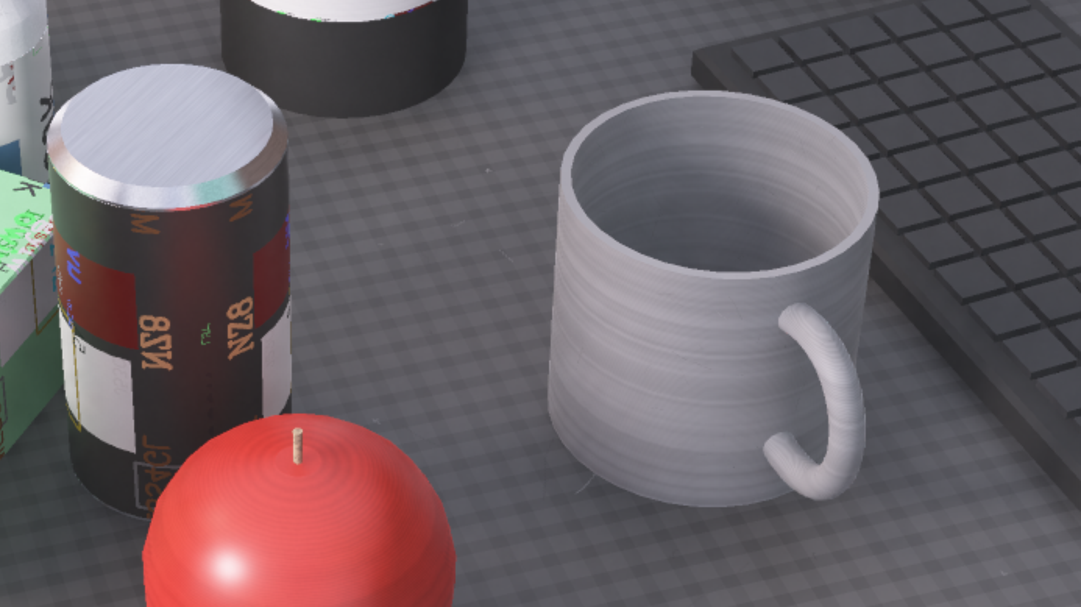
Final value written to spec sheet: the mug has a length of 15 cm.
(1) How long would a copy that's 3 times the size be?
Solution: 45 cm
